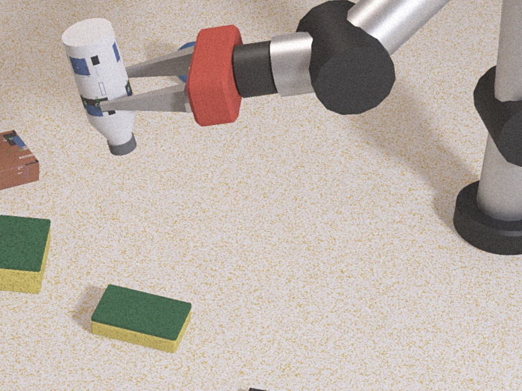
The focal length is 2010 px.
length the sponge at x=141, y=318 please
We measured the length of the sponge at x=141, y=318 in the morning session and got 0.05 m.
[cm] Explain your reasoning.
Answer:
Physical span: about 5.0 cm (your figure)
Answer: 5.0 cm
